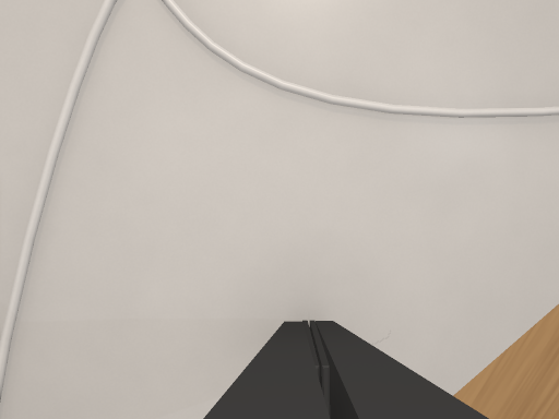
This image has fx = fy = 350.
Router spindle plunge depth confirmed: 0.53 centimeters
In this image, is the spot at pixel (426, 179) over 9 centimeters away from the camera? yes
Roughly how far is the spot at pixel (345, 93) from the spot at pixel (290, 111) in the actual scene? 2.1 centimeters
